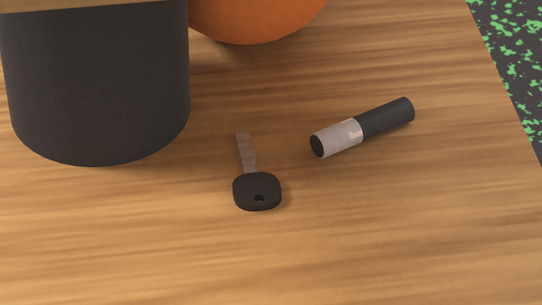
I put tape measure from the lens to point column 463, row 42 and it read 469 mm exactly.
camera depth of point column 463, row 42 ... 469 mm.
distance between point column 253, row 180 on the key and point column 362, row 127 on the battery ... 39 mm.
